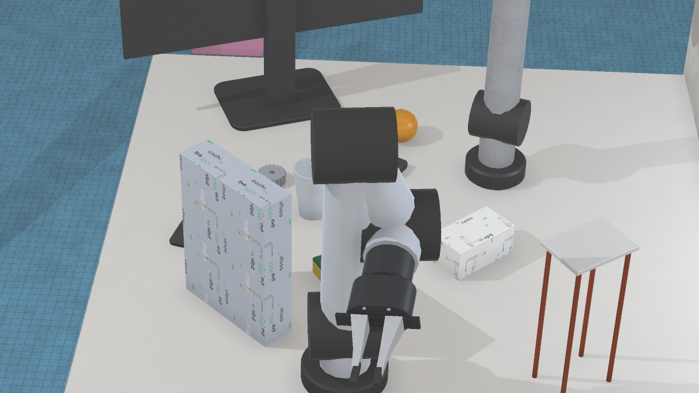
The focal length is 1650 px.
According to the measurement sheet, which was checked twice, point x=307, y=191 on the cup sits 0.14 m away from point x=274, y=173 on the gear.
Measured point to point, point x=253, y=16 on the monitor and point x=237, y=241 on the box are 0.65 m apart.
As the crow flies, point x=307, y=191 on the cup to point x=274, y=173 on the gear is 0.14 m.
